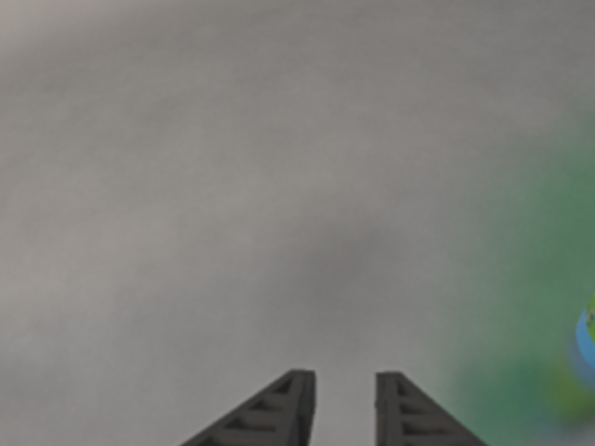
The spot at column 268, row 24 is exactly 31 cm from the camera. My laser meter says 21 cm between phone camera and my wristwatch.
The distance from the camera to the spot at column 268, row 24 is 31 cm.
